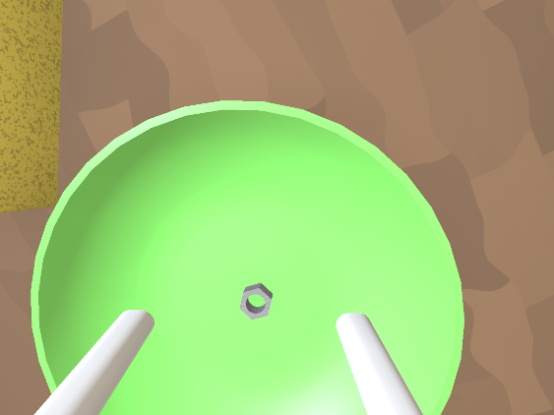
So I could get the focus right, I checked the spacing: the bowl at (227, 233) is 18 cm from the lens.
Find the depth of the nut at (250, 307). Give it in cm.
17.9 cm from the camera.

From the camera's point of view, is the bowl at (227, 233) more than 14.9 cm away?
yes

